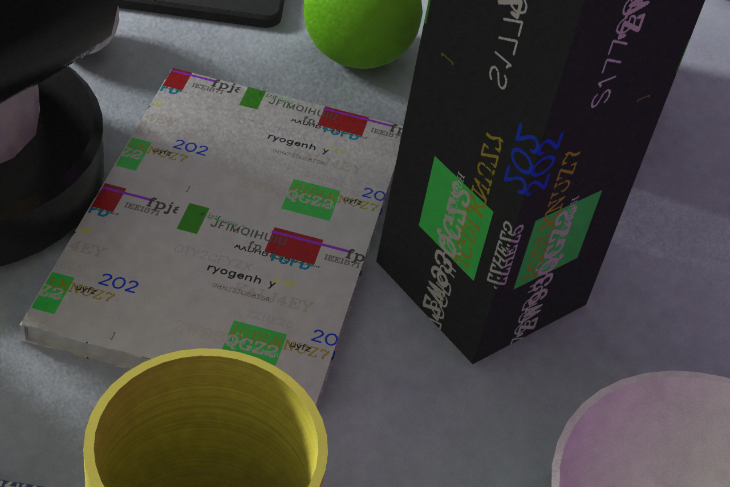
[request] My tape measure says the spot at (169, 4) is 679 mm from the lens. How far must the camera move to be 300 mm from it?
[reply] 379 mm
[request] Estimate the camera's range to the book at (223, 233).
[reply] approximately 555 mm
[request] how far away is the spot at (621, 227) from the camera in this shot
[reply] approximately 609 mm
